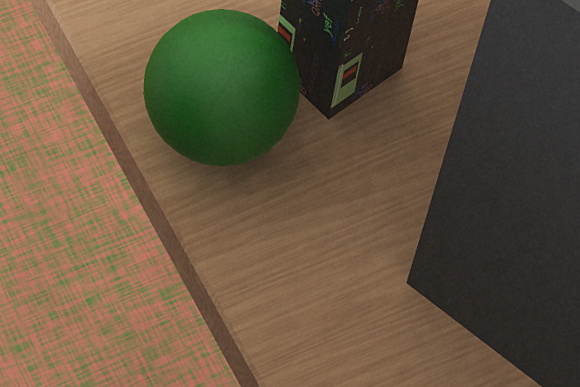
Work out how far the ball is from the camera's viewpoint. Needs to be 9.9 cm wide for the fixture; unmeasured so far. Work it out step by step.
Real span ≈ 6.7 cm
Edge pixels: (151, 122), (291, 52)
Apparent span = sqrt((291 - 151)^2 + (122 - 52)^2) = 157 px
Focal length ≈ 1790 px
Distance = focal length * real span / apparent span = 1790 * 6.7 / 157 = 76.4 cm
